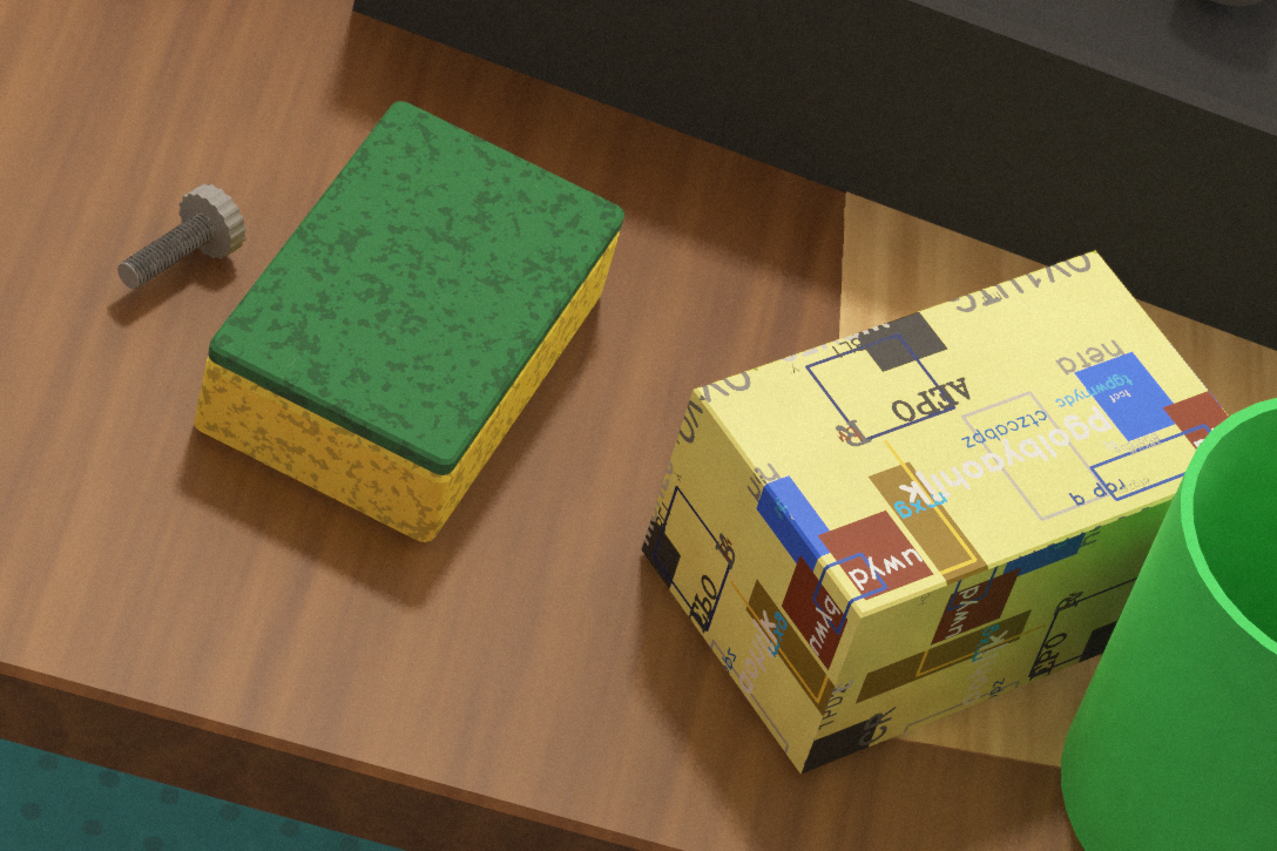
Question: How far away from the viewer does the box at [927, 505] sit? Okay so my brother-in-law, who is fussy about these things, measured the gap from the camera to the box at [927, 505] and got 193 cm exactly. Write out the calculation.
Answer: Distance from the camera = 193.0 cm (your figure)
No estimate is needed, so the answer is 193.0 cm.
